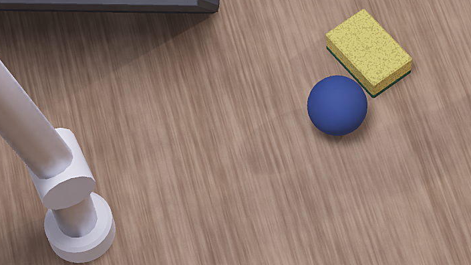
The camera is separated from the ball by 1.56 m.
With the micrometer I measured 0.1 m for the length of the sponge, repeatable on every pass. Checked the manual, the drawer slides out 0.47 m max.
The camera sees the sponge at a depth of 1.76 m.
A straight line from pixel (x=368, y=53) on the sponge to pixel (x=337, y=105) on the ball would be 0.1 m long.
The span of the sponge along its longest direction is 0.1 m.
